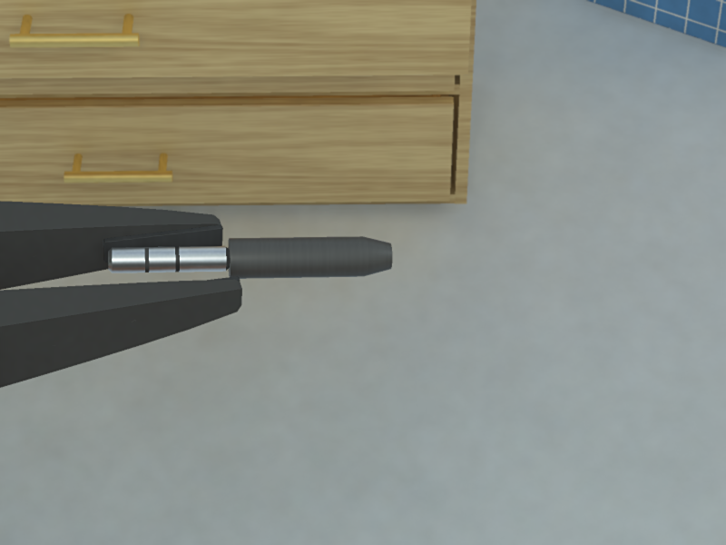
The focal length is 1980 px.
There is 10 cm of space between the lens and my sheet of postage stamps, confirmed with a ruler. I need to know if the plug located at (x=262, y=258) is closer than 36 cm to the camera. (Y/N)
N
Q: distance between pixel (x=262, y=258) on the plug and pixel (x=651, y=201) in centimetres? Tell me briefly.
The distance is about 150 cm.
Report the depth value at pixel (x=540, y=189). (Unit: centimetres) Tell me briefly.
Somewhere near 196 cm.
